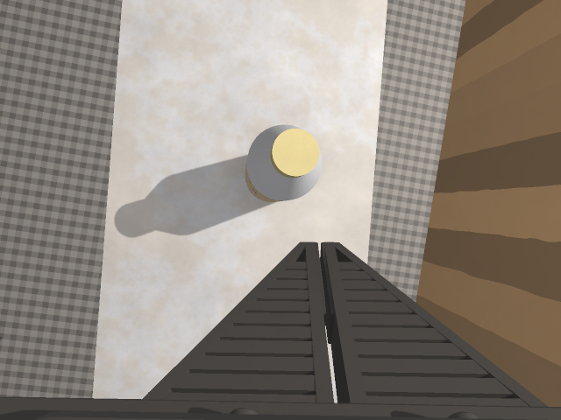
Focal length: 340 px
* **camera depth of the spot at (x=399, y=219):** 39.3cm.
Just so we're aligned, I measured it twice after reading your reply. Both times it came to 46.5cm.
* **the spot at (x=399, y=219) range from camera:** 46.5cm.
